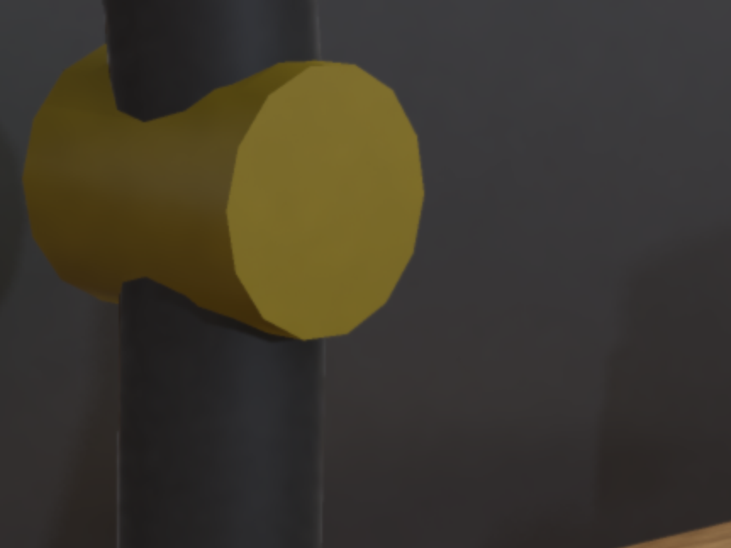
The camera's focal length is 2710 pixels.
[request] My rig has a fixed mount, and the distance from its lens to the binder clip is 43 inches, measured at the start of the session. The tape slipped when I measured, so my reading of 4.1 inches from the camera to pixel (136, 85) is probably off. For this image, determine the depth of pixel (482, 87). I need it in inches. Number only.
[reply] 49.6
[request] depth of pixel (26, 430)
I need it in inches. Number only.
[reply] 43.5
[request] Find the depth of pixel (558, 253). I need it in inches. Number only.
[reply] 51.6
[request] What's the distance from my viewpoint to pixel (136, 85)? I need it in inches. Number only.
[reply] 33.9
